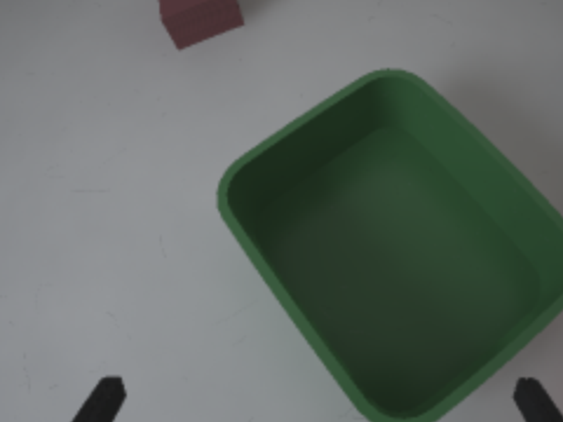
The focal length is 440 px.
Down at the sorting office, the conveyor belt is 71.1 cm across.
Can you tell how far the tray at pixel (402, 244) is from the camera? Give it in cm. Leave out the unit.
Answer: 17
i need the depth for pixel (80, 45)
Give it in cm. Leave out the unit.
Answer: 28
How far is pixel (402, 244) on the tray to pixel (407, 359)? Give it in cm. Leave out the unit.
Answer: 4.6
